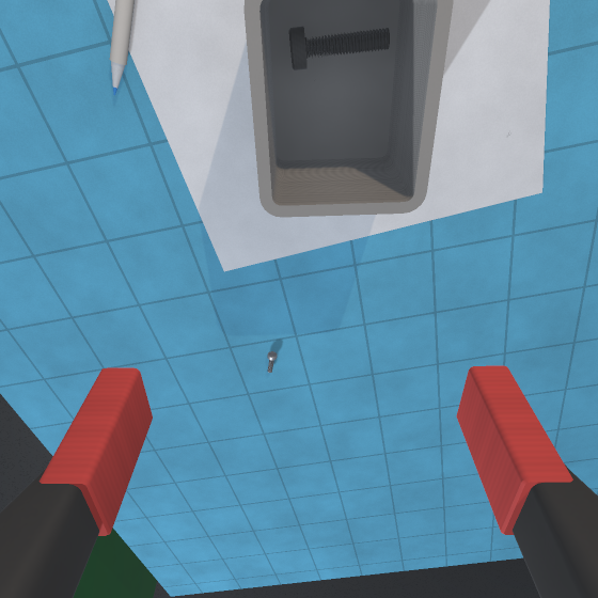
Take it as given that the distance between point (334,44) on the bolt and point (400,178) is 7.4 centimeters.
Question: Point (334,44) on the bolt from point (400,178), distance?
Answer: I get 7.4 centimeters.

